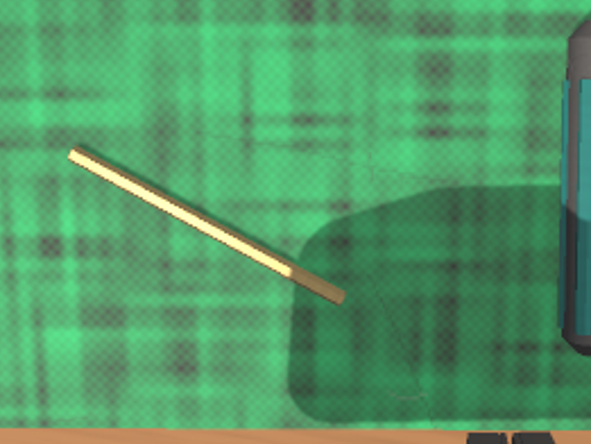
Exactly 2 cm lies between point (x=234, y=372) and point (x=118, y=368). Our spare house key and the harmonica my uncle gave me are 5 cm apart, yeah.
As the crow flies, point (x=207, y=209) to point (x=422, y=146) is 4 cm.
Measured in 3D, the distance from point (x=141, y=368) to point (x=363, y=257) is 4 cm.
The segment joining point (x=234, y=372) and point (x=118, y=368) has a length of 2 cm.
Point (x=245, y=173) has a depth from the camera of 15 cm.
